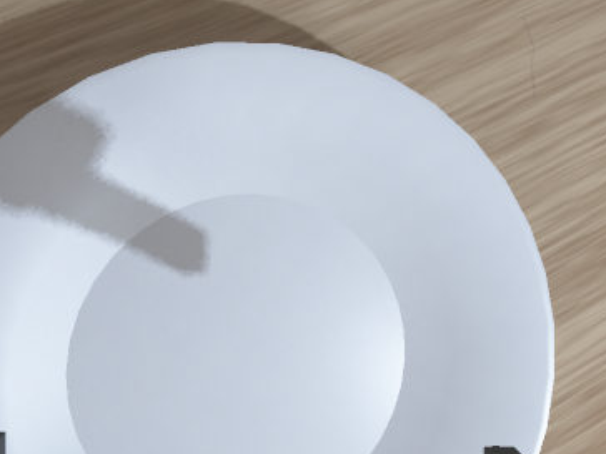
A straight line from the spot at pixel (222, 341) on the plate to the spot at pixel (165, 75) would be 3 inches long.
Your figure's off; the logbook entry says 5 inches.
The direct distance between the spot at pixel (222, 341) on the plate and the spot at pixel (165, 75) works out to 5 inches.
